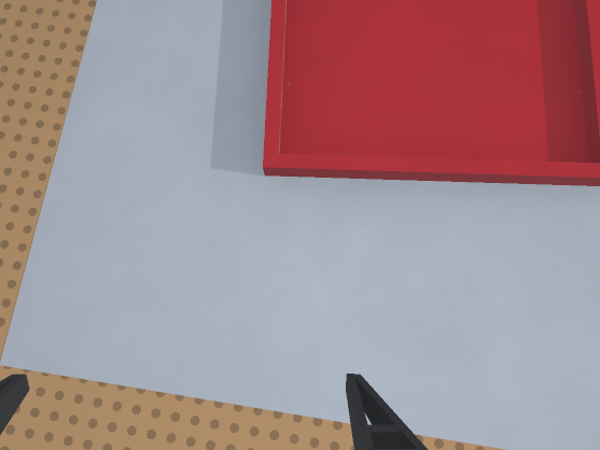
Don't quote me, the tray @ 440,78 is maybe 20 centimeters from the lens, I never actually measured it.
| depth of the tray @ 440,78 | 24.7 centimeters |
